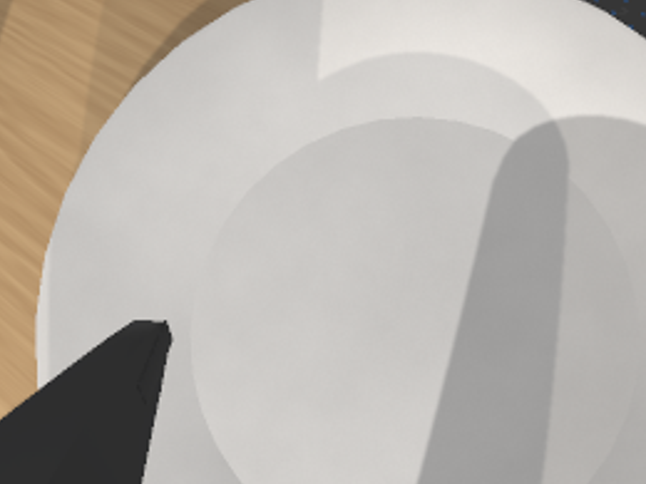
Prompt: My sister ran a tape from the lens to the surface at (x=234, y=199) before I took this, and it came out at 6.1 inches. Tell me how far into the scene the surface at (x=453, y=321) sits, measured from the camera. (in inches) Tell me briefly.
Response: The camera is 5.6 inches from the surface at (x=453, y=321).

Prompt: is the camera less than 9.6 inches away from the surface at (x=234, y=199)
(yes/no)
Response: Yes

